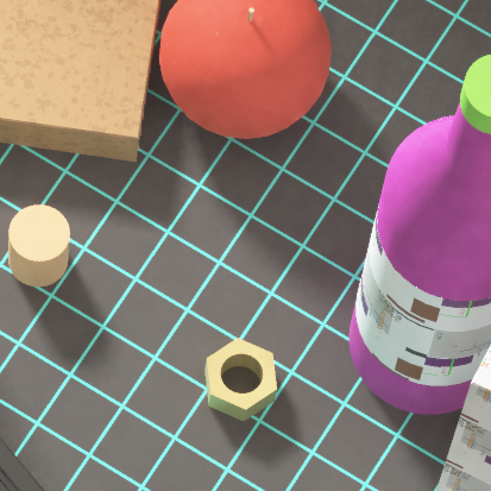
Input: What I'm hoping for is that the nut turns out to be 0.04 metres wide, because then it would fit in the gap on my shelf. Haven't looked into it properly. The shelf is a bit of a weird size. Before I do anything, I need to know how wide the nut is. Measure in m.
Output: 0.03 metres
